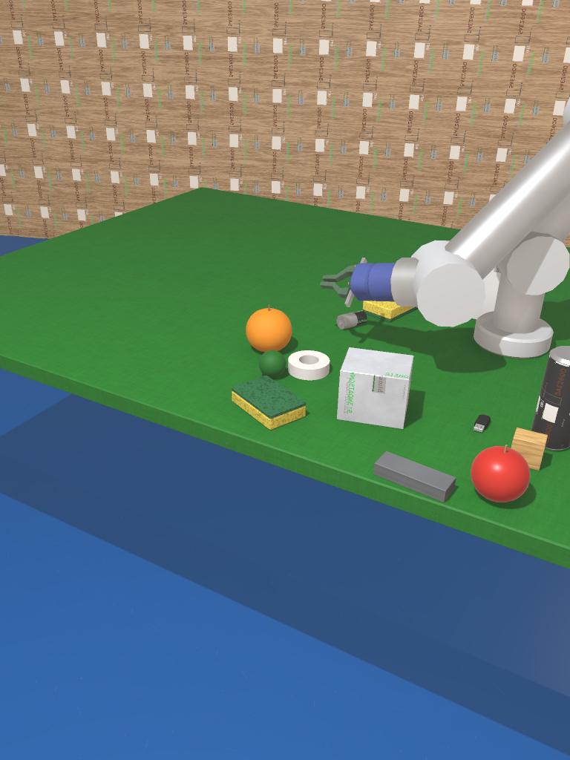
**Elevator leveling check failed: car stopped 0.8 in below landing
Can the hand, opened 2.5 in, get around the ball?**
Yes

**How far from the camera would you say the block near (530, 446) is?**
About 33.8 in

